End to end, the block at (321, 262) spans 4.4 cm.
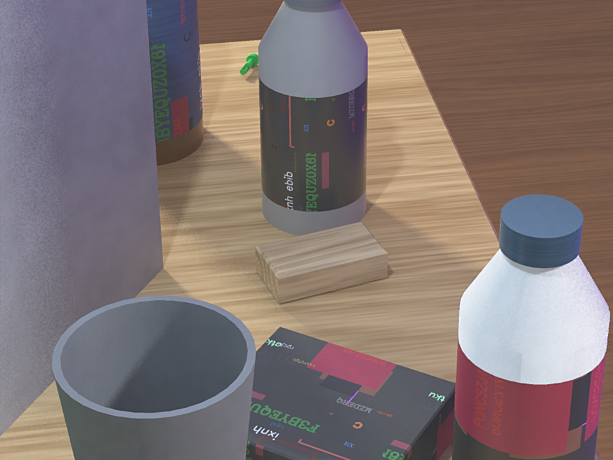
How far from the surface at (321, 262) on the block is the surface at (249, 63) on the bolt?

17.1 cm.

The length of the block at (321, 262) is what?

4.4 cm.

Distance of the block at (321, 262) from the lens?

59.1 cm.

